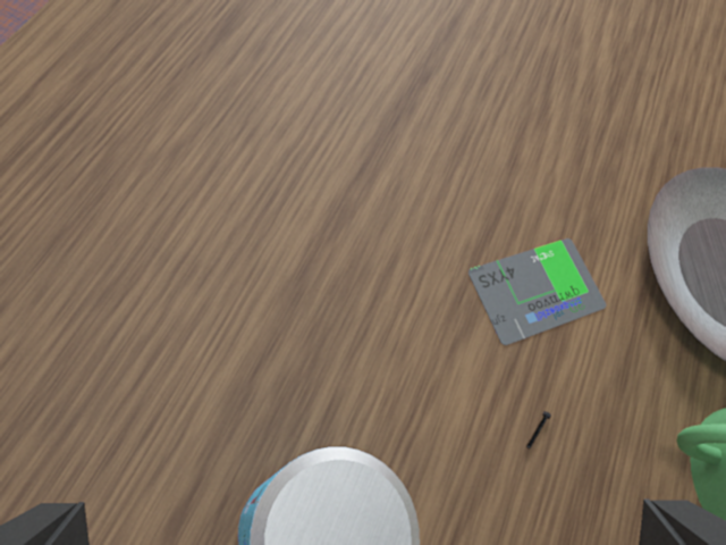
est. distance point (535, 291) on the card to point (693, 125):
9.1 inches.
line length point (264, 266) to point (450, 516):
6.9 inches.
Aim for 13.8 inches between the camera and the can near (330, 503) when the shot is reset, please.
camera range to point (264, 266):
13.6 inches.
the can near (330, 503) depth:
7 inches.
